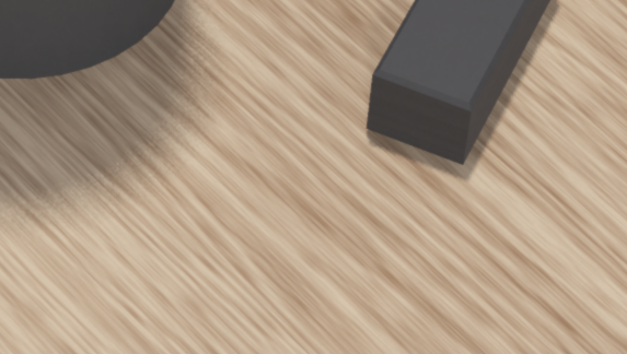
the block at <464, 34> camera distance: 30.7 in
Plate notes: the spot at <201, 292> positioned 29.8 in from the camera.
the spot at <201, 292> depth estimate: 29.8 in
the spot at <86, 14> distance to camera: 30.8 in
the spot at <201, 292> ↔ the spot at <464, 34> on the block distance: 3.7 in
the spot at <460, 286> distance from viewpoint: 30 in
